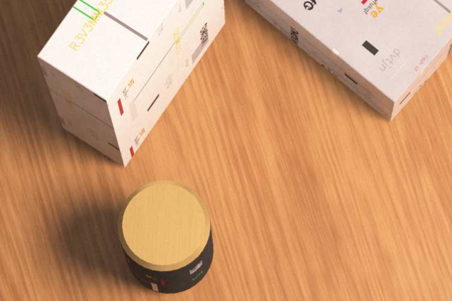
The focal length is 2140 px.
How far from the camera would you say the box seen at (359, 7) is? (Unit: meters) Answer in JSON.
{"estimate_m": 1.79}
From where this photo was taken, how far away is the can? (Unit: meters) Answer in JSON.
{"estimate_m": 1.7}
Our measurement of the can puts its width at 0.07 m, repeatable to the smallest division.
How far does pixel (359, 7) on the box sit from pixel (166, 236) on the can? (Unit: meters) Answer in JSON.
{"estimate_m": 0.26}
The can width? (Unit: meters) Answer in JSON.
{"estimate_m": 0.07}
